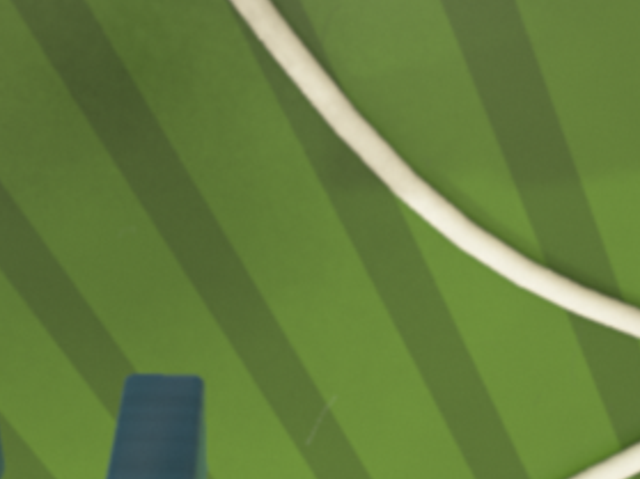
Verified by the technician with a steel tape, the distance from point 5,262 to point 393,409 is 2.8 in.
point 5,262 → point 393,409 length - 2.8 in
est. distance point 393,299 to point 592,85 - 1.8 in
